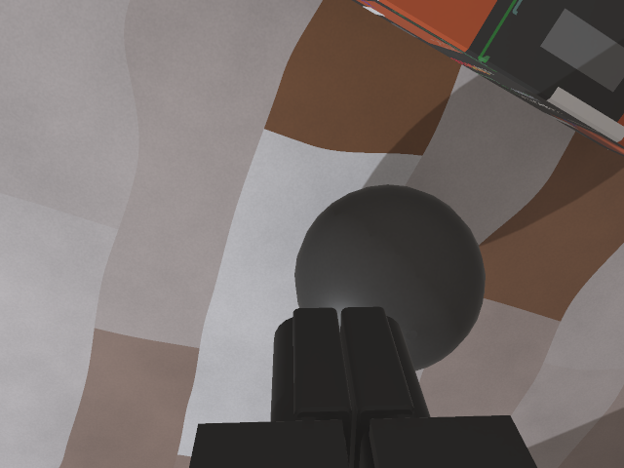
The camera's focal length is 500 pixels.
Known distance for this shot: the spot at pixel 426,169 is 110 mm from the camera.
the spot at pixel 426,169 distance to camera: 110 mm
